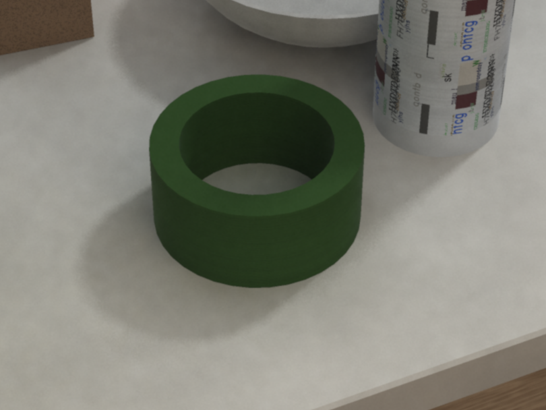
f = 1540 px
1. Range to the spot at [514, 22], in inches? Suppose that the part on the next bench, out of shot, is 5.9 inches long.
Its depth is about 35.5 inches.
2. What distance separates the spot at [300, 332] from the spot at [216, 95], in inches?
Straight line: 5.2 inches.
